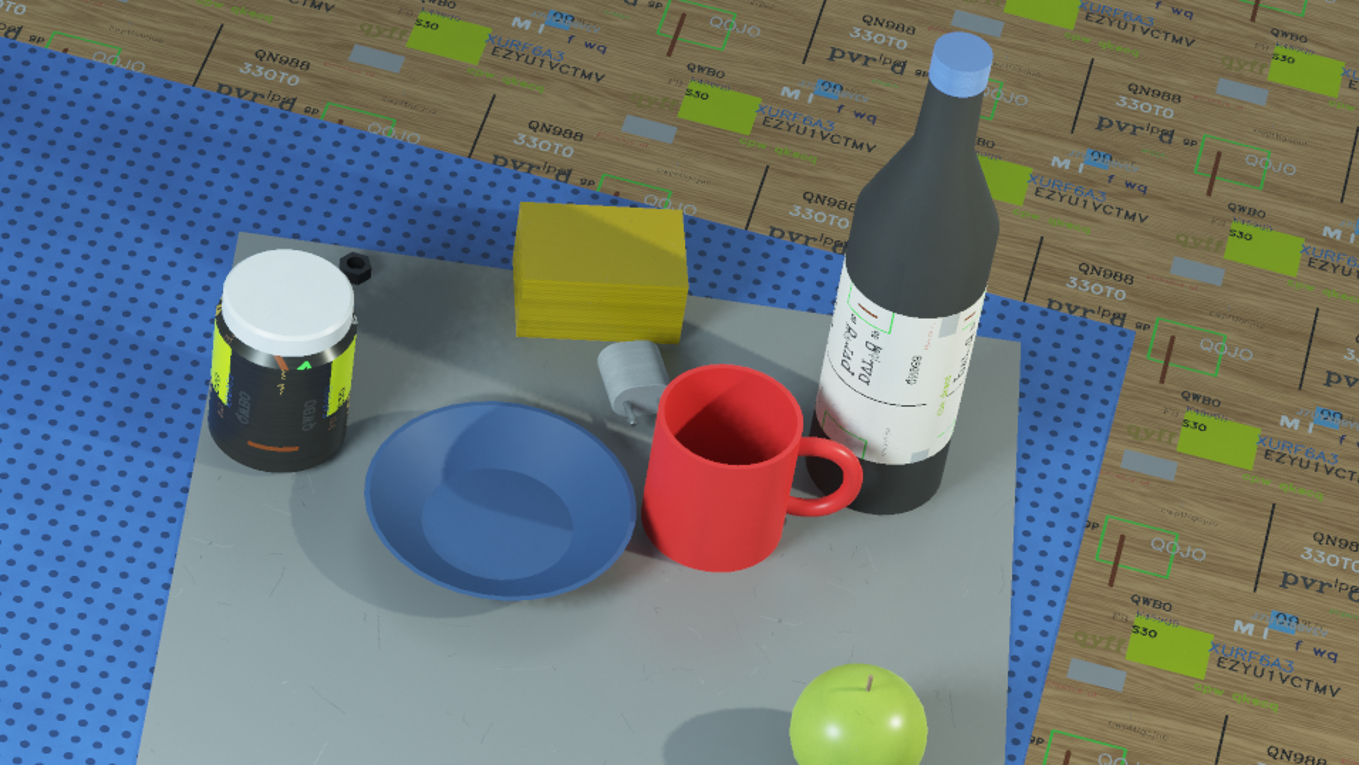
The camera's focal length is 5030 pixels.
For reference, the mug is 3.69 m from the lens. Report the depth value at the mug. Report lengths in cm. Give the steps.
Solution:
Distance ~ 369.0 cm (as stated)
No estimate is needed, so the answer is 369.0 cm.
